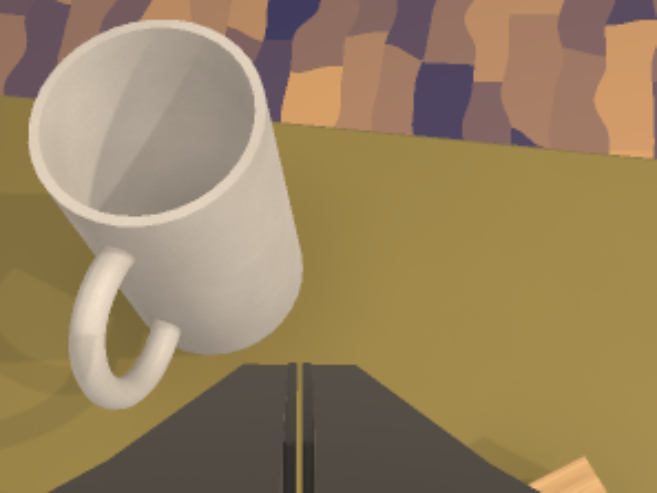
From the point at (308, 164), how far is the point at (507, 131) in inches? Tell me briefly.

About 35.4 in.

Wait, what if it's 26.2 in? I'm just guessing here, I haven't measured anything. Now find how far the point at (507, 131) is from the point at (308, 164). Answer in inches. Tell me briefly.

Close to 35.4 in.

